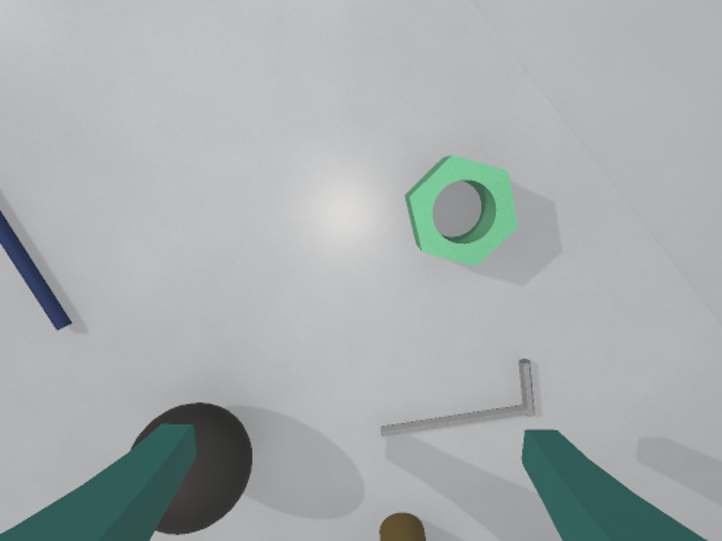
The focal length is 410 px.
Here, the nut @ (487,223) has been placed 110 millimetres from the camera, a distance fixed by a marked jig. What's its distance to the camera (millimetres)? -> The answer is 110 millimetres.
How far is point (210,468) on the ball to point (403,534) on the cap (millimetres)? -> It comes to 68 millimetres.
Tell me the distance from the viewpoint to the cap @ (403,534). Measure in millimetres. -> That's 132 millimetres.
